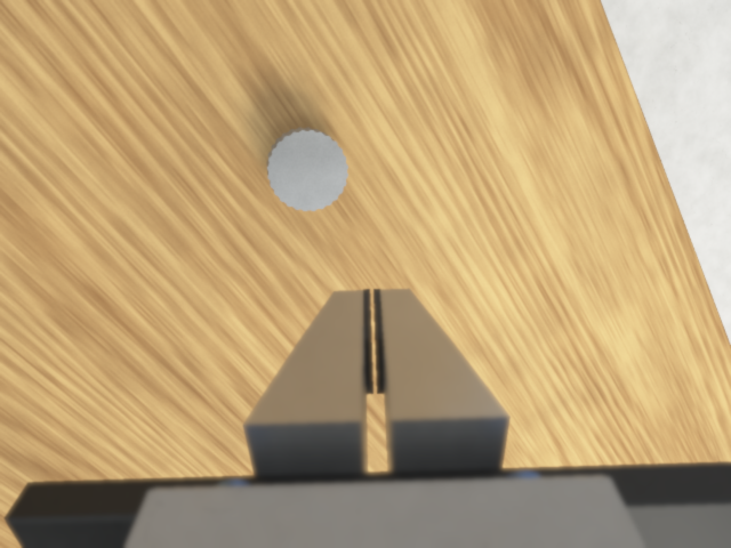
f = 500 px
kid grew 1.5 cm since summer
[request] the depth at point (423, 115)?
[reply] 25.4 cm
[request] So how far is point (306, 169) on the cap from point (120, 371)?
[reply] 14.9 cm
